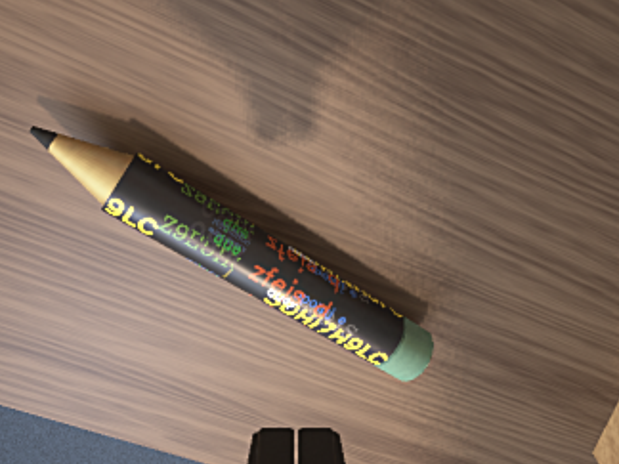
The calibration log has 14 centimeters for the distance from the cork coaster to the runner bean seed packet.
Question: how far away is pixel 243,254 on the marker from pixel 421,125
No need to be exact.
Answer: Around 6 centimeters.

